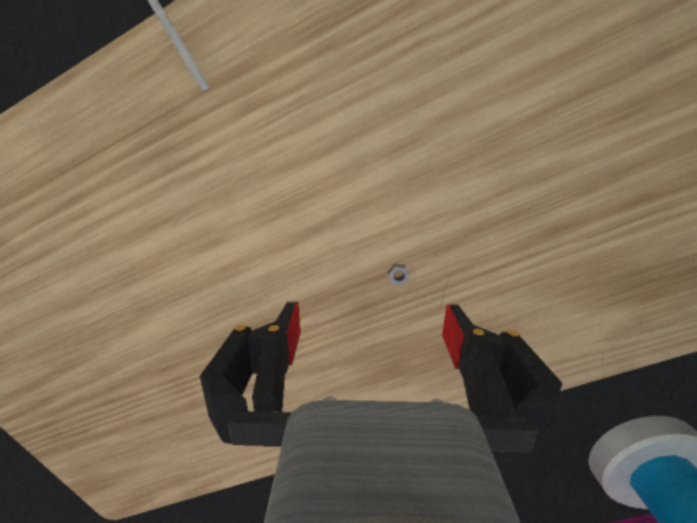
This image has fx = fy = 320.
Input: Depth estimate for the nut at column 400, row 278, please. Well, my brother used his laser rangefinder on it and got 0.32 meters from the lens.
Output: 0.32 meters
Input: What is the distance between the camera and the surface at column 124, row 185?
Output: 0.3 meters
